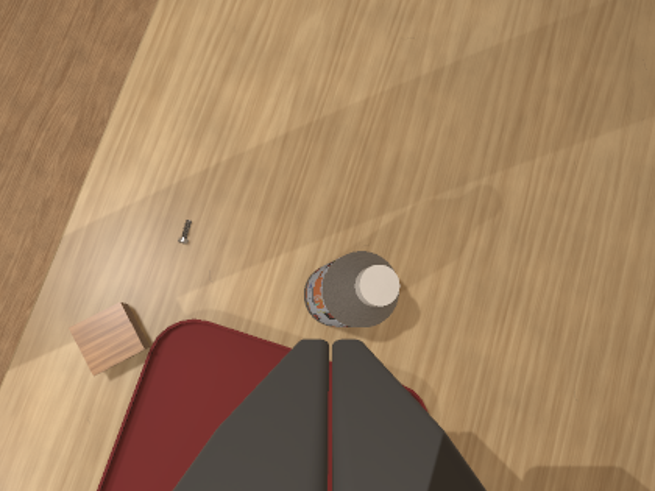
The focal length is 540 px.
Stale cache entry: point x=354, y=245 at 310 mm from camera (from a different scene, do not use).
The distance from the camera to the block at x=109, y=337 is 443 mm.
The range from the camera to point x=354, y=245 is 544 mm.
